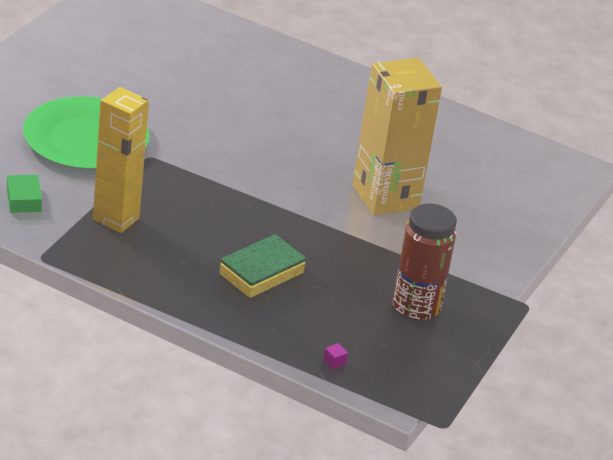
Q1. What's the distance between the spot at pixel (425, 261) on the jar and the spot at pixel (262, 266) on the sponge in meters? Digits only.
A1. 0.21

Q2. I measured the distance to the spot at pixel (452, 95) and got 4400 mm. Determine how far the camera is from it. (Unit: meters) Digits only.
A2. 4.4

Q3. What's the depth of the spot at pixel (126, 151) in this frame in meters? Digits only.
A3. 2.41

